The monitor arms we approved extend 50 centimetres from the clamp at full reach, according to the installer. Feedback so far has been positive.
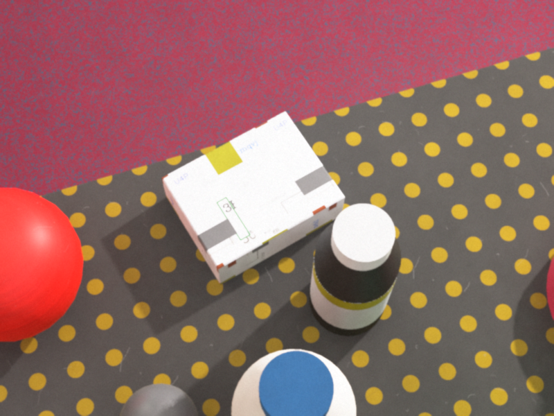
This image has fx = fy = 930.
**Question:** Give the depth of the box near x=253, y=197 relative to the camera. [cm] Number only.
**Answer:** 54.1

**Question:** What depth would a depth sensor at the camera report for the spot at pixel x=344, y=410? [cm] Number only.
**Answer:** 40.1

